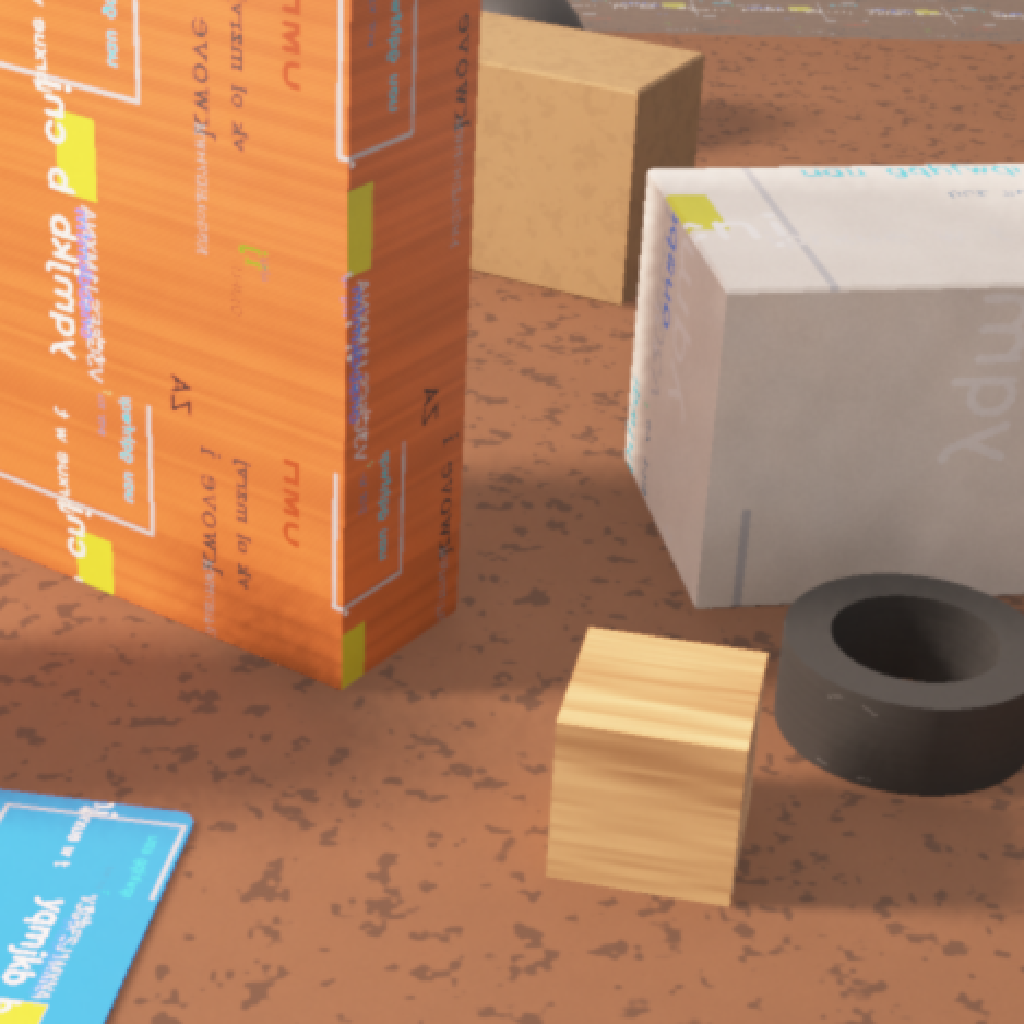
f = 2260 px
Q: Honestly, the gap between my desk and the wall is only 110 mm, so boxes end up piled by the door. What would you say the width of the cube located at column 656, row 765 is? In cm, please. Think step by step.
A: Distance: about 37.3 cm
Edges: (555, 751), (751, 780)
Size in the image = sqrt((751 - 555)^2 + (780 - 751)^2) = 198 px
True size = distance * size in the image / focal length = 37.3 * 198 / 2260 = 3.3 cm
